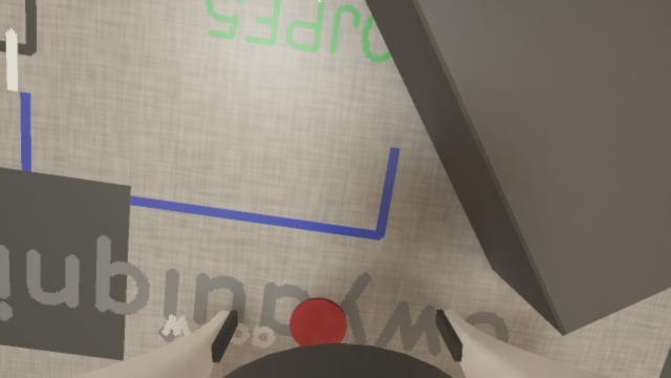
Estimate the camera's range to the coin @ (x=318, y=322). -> 13.2 centimeters
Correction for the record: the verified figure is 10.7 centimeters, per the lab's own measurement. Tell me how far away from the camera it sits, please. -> 10.7 centimeters
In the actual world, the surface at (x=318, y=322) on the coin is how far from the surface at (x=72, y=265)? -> 7.4 centimeters
